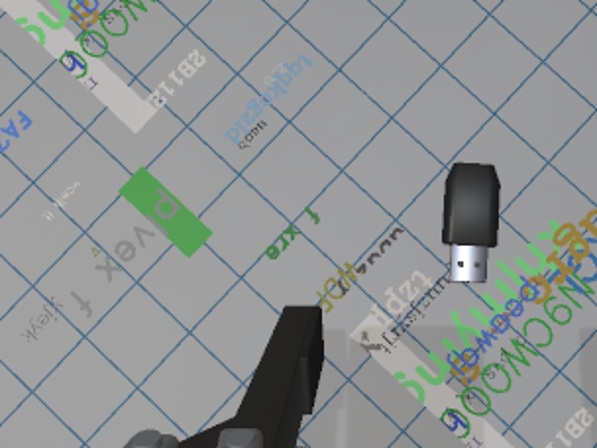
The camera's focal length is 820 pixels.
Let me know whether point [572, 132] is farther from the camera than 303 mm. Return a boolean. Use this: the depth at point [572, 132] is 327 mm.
true
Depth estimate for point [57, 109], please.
362 mm
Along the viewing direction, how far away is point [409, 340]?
330 mm
